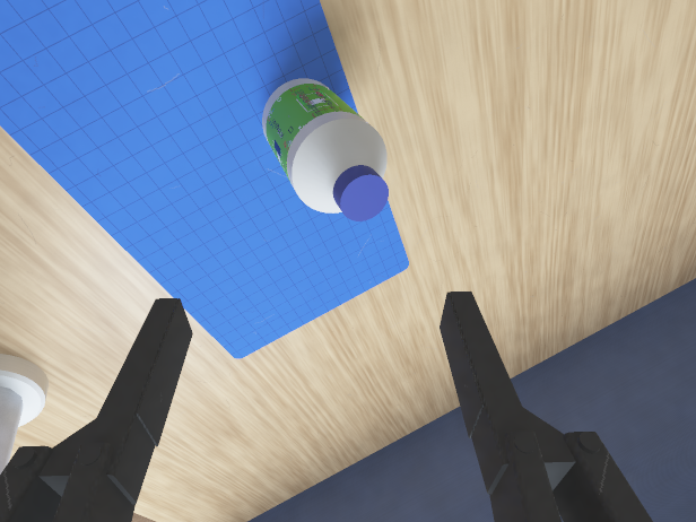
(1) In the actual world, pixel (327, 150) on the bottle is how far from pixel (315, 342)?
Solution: roughly 31.1 cm
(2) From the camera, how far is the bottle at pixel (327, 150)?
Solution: roughly 24.5 cm
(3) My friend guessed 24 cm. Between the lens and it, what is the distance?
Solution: roughly 24.5 cm
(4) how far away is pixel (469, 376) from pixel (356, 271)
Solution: roughly 34.4 cm
